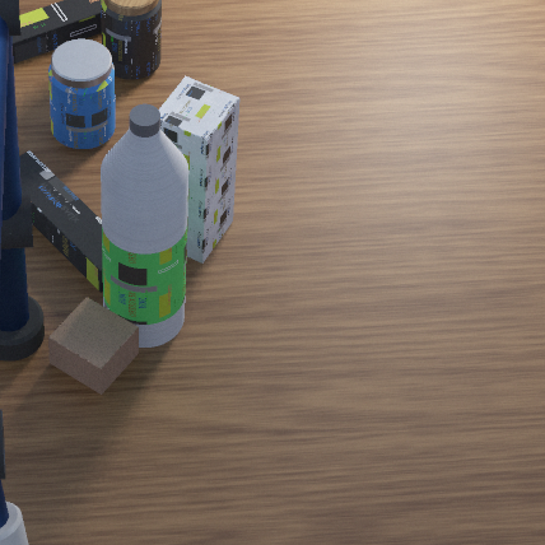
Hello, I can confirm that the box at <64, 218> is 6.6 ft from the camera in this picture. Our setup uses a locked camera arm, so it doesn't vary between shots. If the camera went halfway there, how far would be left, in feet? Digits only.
3.3
